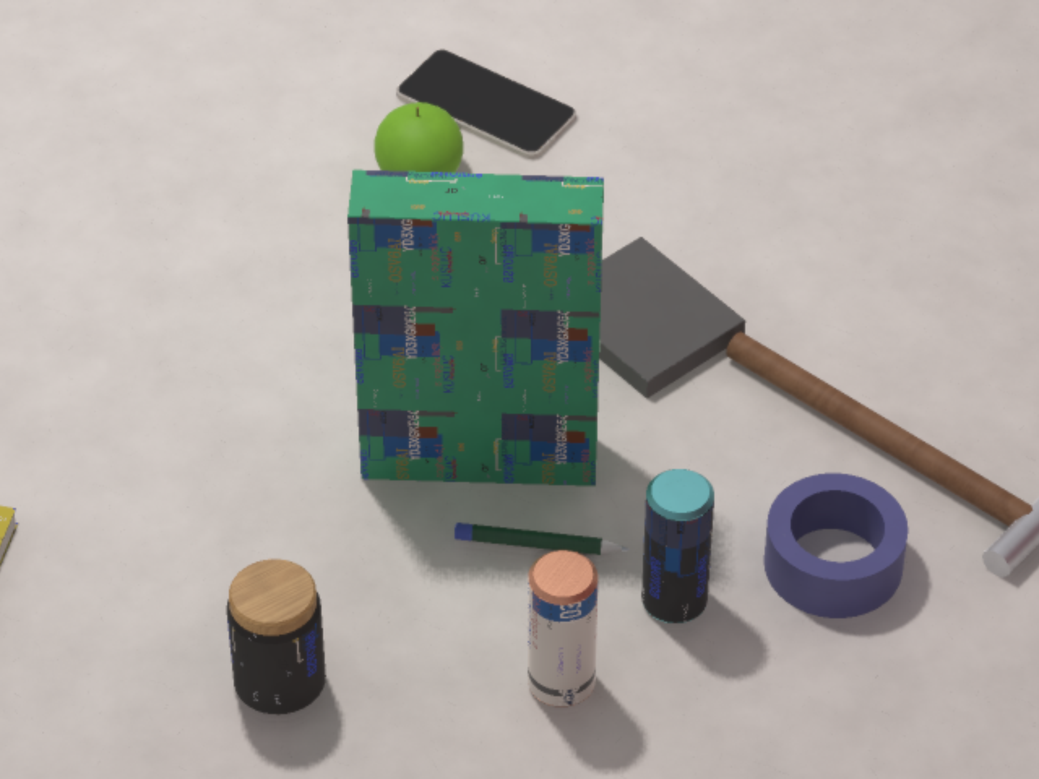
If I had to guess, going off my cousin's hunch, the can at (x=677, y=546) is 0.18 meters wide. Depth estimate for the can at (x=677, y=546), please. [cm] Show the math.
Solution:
Physical size ~ 5.1 cm
Edges: (645, 544), (710, 547)
Apparent size = sqrt((710 - 645)**2 + (547 - 544)**2) = 65 px
Focal length ~ 3270 px
Distance from the camera = focal length * physical size / apparent size = 3270 * 5.1 / 65 = 256.6 cm
